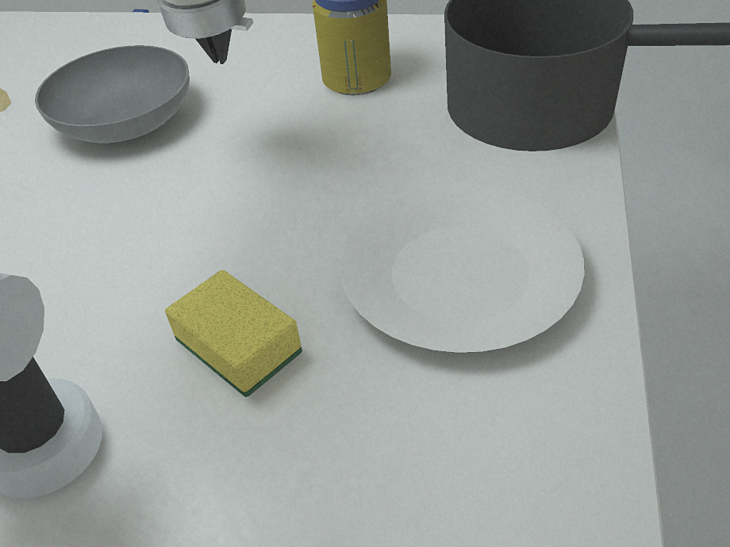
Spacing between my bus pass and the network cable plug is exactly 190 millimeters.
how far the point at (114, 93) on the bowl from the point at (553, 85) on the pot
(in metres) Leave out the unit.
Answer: 0.55
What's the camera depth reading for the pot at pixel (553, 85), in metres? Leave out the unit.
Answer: 0.774
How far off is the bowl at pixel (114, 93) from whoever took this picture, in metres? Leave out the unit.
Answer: 0.975
